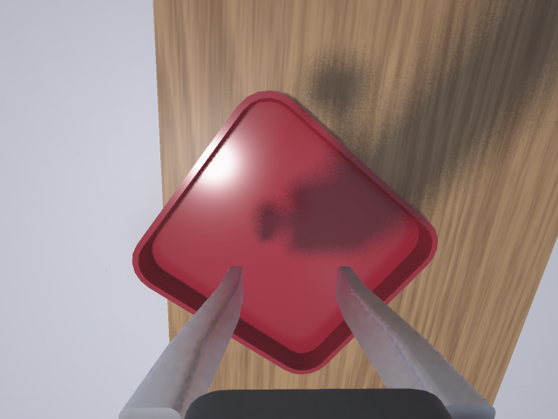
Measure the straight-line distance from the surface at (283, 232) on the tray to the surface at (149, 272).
approx. 11.5 centimetres
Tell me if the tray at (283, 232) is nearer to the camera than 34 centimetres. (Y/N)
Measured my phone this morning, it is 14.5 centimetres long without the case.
Y
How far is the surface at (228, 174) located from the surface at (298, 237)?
approx. 7.9 centimetres
